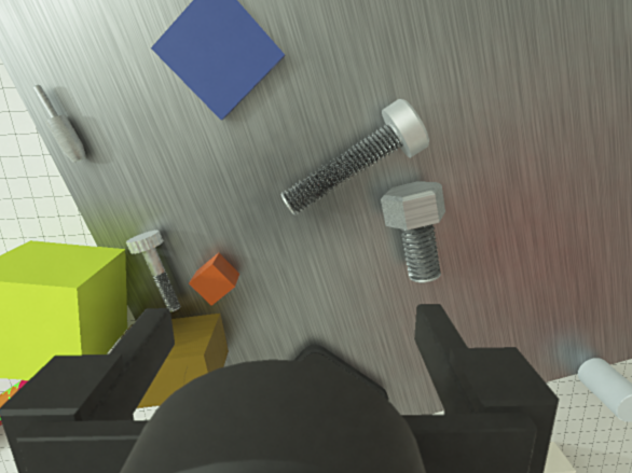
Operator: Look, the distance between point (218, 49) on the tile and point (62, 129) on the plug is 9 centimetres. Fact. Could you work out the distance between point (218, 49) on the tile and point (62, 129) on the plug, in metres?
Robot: 0.09 metres
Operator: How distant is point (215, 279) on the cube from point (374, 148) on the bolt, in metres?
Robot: 0.113 metres
